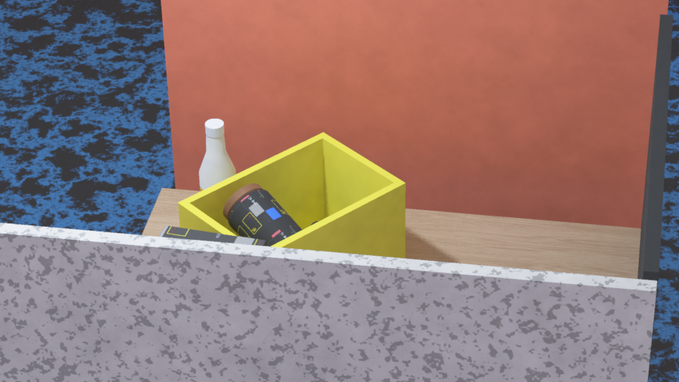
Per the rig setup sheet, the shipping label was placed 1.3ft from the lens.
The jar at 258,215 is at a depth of 9.8ft.
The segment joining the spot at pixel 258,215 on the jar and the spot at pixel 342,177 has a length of 0.8ft.
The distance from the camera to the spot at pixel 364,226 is 9.9ft.
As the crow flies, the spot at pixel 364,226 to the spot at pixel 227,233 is 0.7ft.
